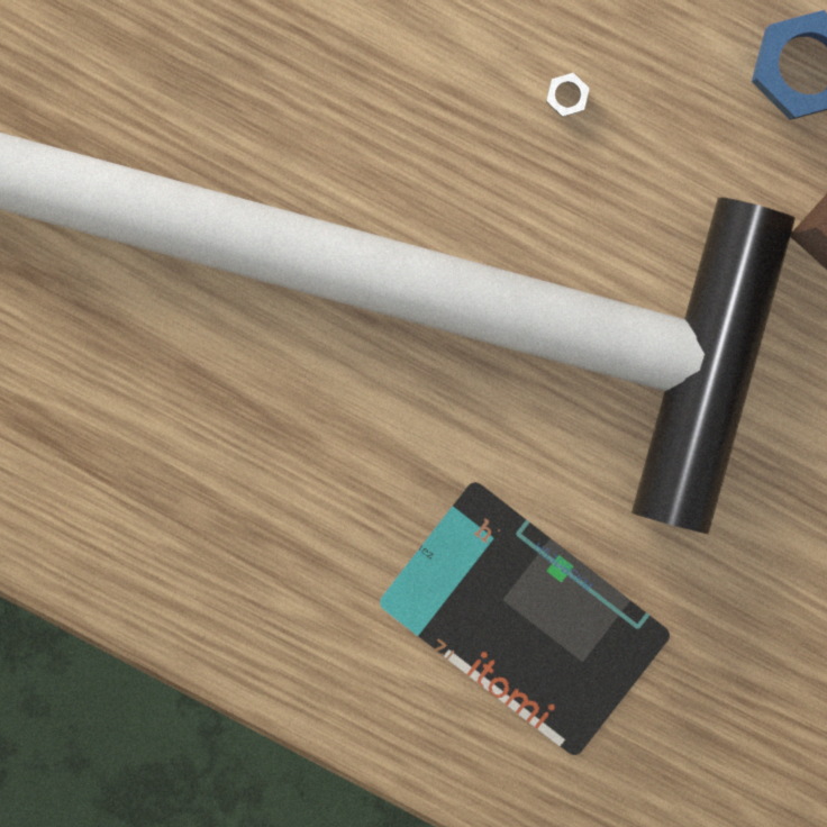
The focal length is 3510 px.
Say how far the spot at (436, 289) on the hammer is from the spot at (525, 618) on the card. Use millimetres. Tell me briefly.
Close to 118 millimeters.

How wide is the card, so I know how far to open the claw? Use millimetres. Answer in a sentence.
I'd estimate 53 millimeters.

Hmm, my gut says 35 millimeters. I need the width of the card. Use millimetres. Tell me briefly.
Something like 53 millimeters.

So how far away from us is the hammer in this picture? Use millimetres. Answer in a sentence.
I'd say 1166 millimeters.

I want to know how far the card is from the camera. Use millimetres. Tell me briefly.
Close to 1193 millimeters.

